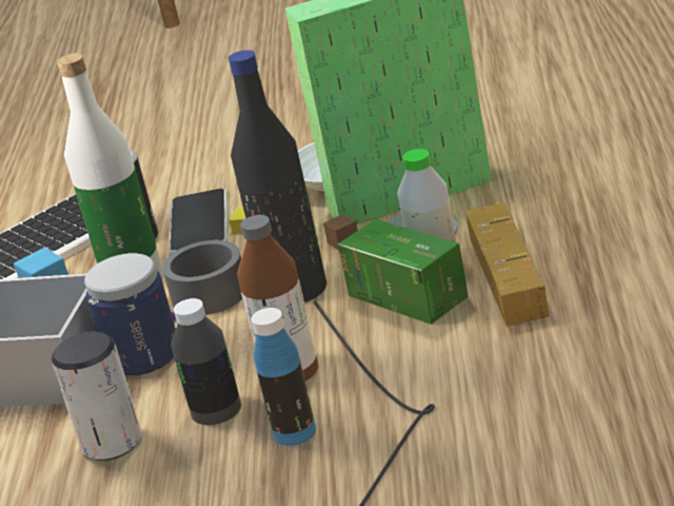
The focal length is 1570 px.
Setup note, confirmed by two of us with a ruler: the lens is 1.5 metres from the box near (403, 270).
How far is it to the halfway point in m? 0.75 metres
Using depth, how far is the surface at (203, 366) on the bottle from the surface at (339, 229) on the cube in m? 0.31 metres
